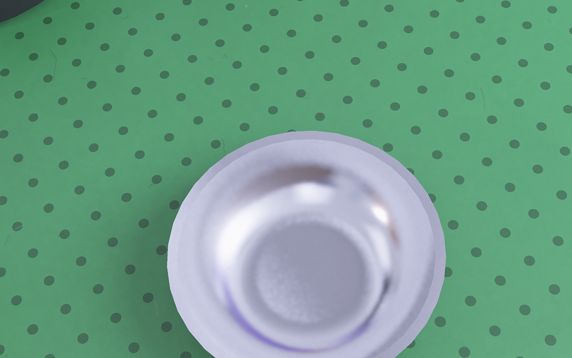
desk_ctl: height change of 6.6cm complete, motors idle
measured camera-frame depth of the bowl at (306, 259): 28.7cm
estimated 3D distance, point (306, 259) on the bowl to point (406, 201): 3.5cm
